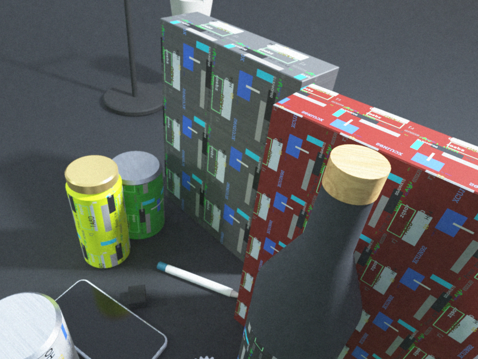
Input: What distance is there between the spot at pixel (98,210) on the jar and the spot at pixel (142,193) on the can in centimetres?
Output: Approximately 7.2 centimeters
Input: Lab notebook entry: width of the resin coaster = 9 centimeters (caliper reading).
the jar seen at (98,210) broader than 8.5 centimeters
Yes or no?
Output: No
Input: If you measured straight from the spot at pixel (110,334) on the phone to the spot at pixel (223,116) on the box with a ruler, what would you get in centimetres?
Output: Approximately 27.9 centimeters
